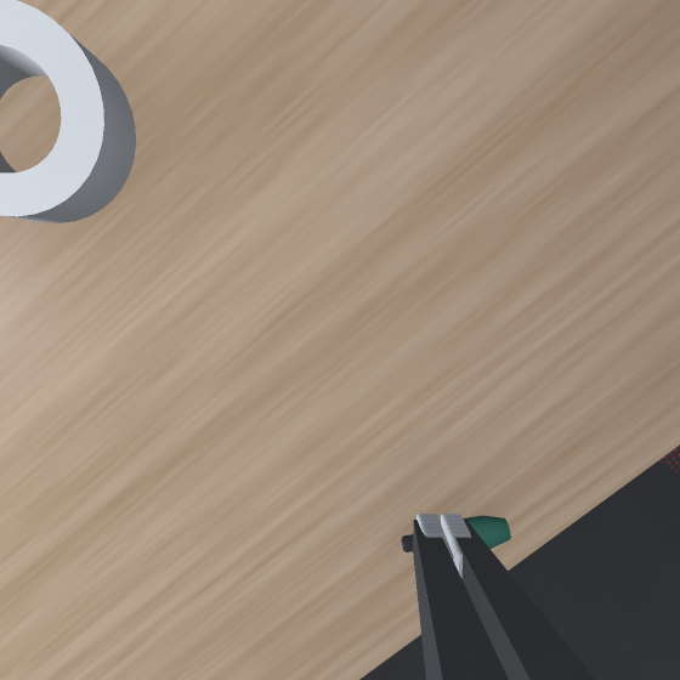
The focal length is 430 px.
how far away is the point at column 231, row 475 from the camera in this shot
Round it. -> 15 centimeters
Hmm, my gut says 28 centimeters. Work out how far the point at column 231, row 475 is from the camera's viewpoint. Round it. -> 15 centimeters
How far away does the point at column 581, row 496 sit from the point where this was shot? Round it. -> 16 centimeters
